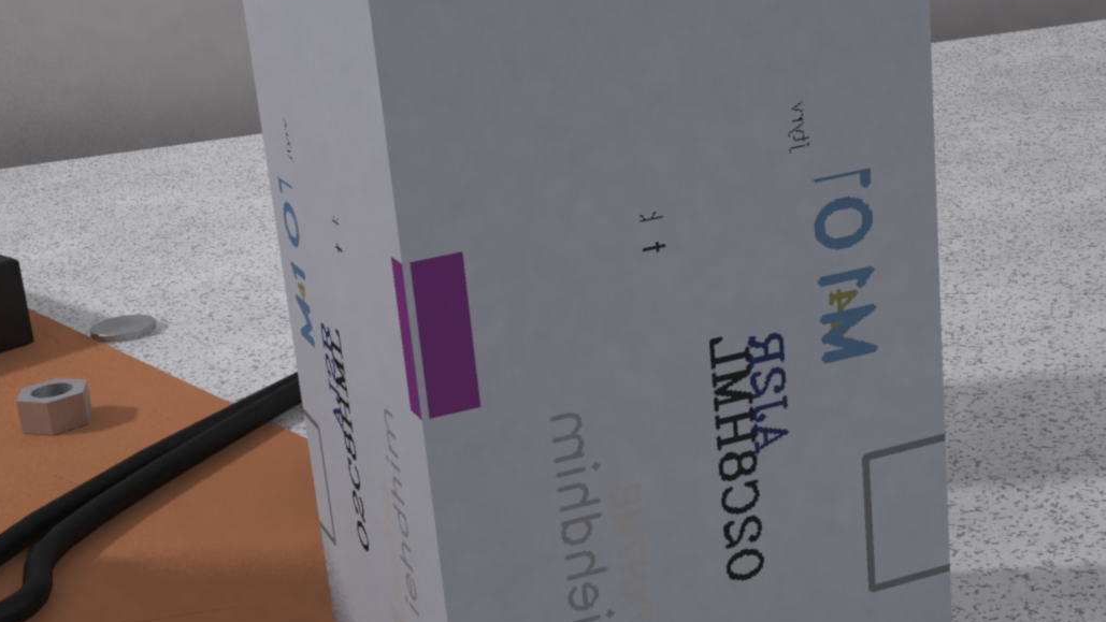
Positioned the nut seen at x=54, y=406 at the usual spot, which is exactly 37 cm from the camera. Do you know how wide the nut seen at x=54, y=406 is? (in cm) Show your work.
Distance from the camera ≈ 37.0 cm (from the question)
Opposite edges: (18, 414), (89, 400)
Apparent size = √((89 - 18)² + (414 - 400)²) = 72 px
Focal length ≈ 1810 px
Physical size = distance from the camera × apparent size / focal length = 37.0 × 72 / 1810 = 1.5 cm
